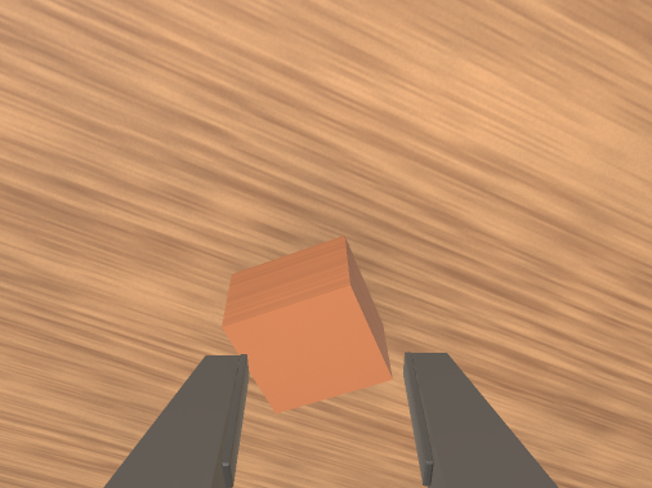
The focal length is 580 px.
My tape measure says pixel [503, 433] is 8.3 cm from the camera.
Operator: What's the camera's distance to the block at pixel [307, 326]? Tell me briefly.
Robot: The camera is 12.9 cm from the block at pixel [307, 326].
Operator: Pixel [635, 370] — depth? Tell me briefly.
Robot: 16.8 cm.
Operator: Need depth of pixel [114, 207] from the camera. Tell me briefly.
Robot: It's 13.6 cm away.
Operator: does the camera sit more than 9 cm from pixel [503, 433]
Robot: No.
